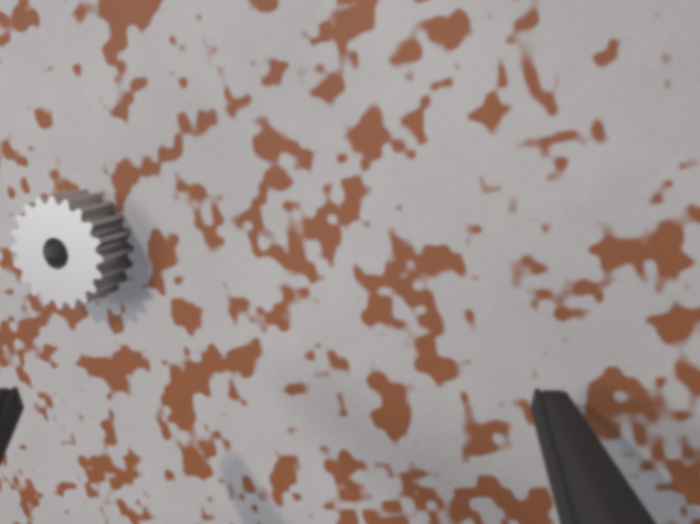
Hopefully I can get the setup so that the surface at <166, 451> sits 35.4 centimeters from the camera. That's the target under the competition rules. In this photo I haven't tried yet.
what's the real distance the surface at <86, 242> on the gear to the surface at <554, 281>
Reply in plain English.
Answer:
A string stretched from the surface at <86, 242> on the gear to the surface at <554, 281> would measure 9 centimeters.
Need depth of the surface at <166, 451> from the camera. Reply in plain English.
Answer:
The camera sees the surface at <166, 451> at a depth of 17.6 centimeters.
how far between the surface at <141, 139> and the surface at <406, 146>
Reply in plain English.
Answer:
Straight-line distance, the surface at <141, 139> to the surface at <406, 146>: 5.6 centimeters.
